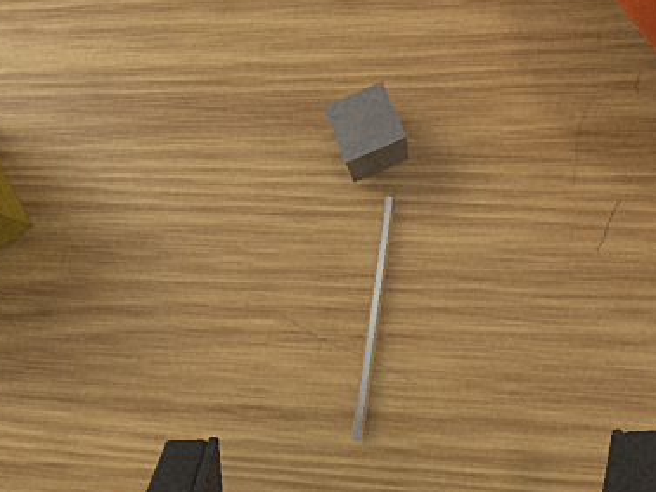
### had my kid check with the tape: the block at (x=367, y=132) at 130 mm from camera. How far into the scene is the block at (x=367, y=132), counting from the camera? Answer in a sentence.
It's 130 mm.

